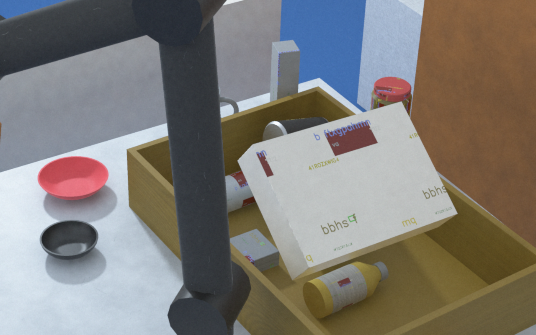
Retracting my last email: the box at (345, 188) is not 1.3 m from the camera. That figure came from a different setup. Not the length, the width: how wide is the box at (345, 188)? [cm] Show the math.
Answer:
Distance ≈ 182.0 cm
Opposite edges: (324, 123), (371, 251)
Size in the image = √((371 - 324)² + (251 - 123)²) = 136 px
Focal length ≈ 1190 px
True size = distance × size in the image / focal length = 182.0 × 136 / 1190 = 20.8 cm
